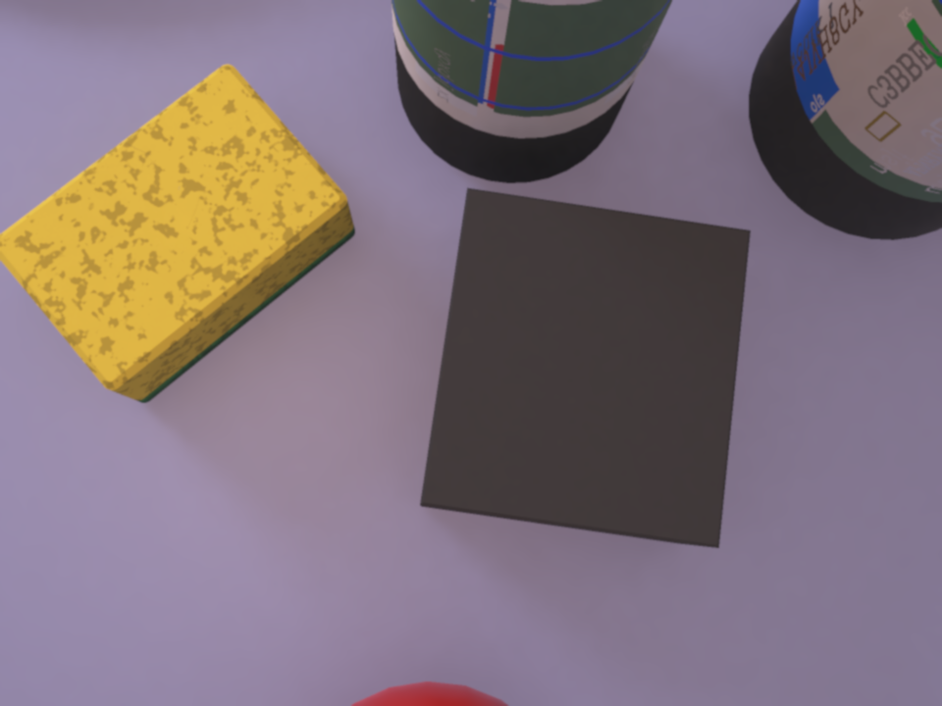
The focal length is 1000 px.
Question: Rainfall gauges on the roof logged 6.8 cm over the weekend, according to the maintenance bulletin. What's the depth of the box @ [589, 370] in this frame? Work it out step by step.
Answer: Real span ≈ 8.0 cm
Opposite edges: (443, 347), (734, 389)
Span in pixels = √((734 - 443)² + (389 - 347)²) = 294 px
Depth = focal length × real span / span in pixels = 1000 × 8.0 / 294 = 27.2 cm
